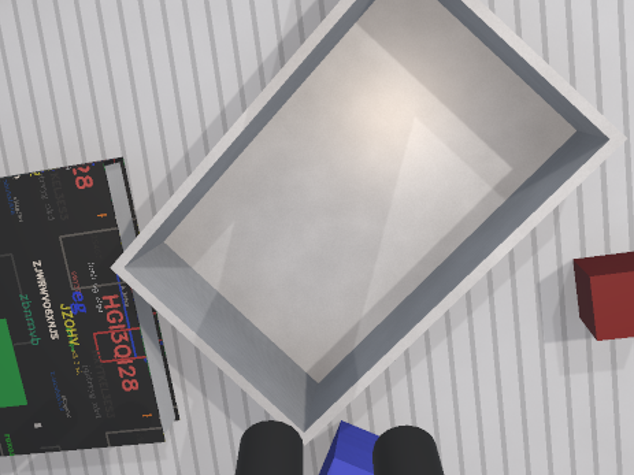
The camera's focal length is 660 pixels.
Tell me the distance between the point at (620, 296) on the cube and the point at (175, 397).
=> Approximately 23.2 centimetres.
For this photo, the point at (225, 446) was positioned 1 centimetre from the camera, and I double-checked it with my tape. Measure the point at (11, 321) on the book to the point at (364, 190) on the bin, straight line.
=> Straight line: 19.5 centimetres.
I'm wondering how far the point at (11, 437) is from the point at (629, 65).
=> 36.3 centimetres or so.
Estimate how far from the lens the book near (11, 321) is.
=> 34.1 centimetres, roughly.
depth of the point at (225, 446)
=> It looks closer to 36.8 centimetres, so I'd double-check that 1 centimetre.
